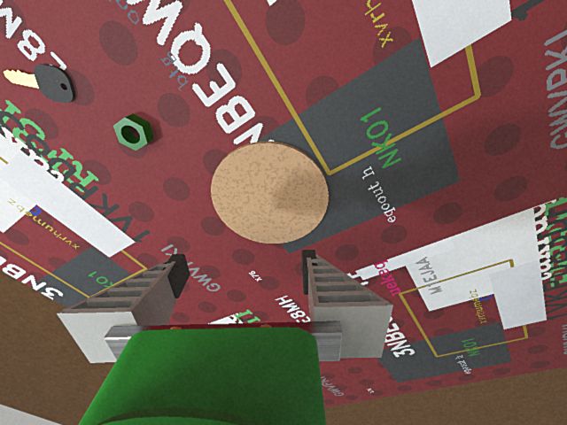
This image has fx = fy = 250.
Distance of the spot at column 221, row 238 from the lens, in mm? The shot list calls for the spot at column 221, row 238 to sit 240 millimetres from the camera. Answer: approx. 230 millimetres
